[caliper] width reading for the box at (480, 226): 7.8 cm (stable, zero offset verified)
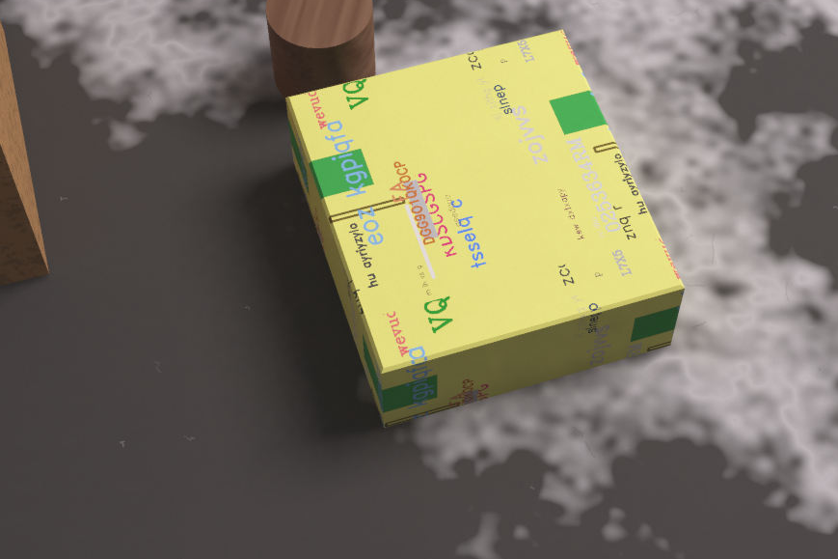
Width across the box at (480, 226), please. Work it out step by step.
Real size = 7.8 cm, as given
There's nothing to calculate: the width is 7.8 cm.
